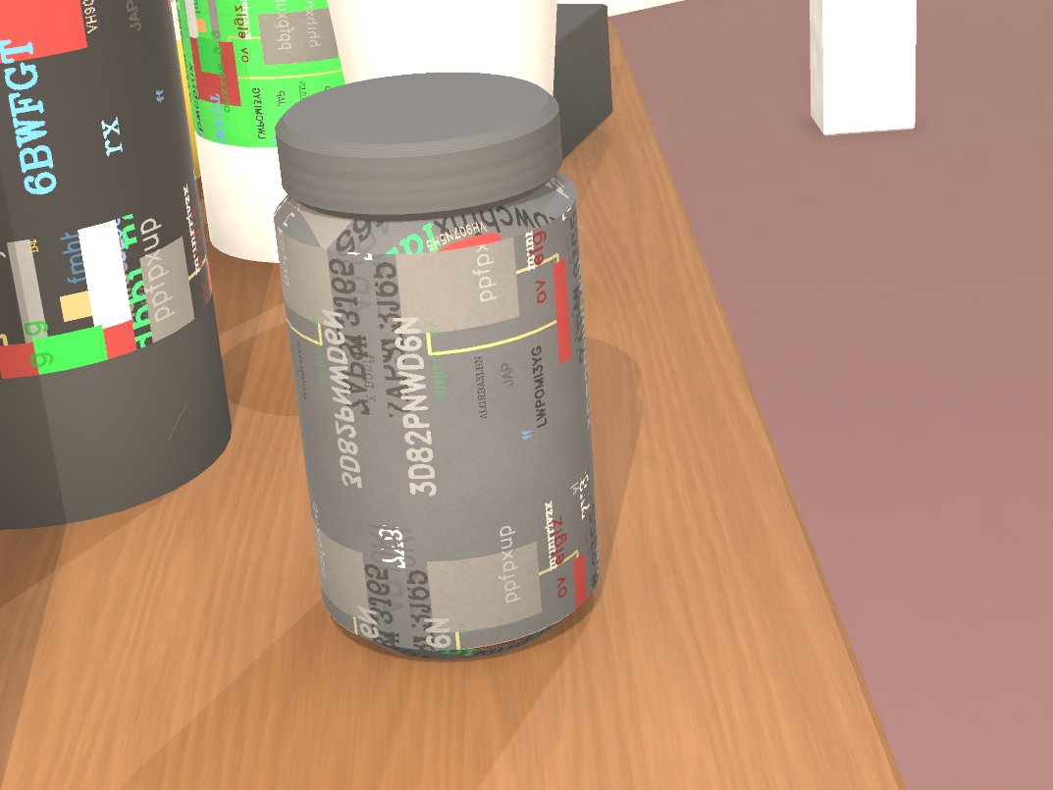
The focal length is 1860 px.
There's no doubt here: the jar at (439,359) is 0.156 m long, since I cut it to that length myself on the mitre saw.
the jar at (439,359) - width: 0.076 m.
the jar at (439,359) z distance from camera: 0.459 m.
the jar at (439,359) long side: 0.156 m.
